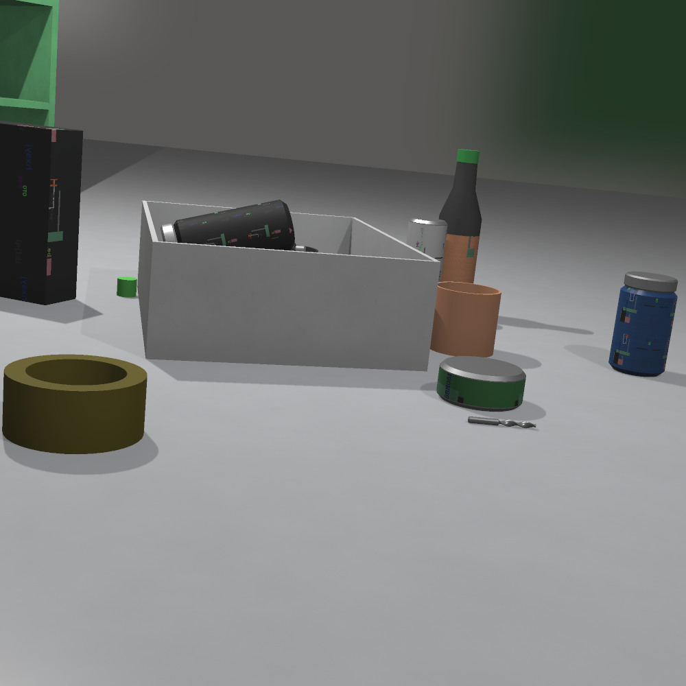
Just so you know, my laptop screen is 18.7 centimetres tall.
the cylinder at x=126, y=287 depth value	132.3 centimetres
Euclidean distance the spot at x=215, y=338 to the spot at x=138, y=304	28.5 centimetres
